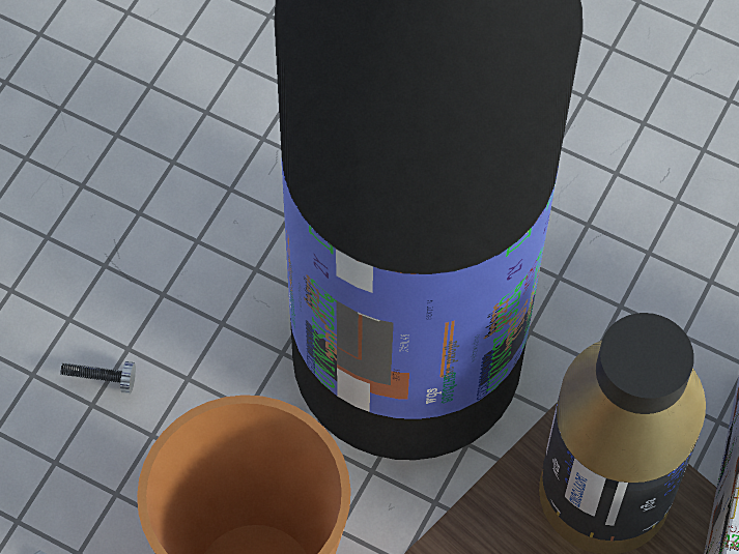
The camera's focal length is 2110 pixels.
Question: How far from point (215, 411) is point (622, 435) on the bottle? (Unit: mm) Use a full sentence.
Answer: A string stretched from point (622, 435) on the bottle to point (215, 411) would measure 134mm.

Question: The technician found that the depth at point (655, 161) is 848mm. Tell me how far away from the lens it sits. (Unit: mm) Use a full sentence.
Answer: The camera sees point (655, 161) at a depth of 848mm.

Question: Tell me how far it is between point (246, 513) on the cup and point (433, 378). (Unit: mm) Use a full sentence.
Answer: The 3D distance between point (246, 513) on the cup and point (433, 378) comes to 93mm.

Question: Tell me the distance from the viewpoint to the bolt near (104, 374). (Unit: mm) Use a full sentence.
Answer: The bolt near (104, 374) is at a depth of 795mm.

